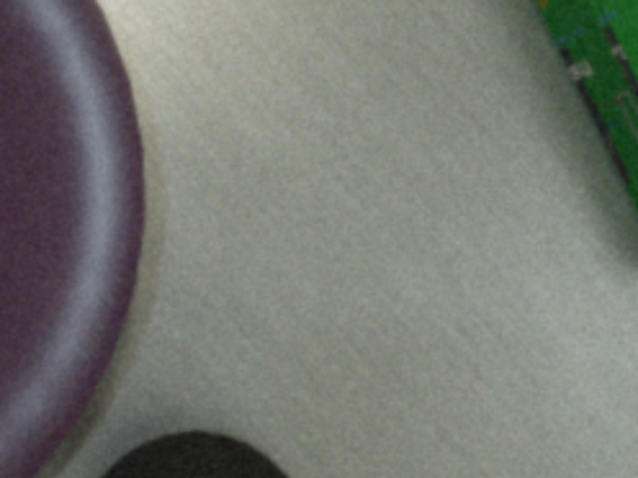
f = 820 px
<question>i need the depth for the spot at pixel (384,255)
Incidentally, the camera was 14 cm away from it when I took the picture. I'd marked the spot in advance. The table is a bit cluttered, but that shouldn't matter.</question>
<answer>14 cm</answer>
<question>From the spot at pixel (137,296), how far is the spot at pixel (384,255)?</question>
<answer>About 4.1 cm</answer>
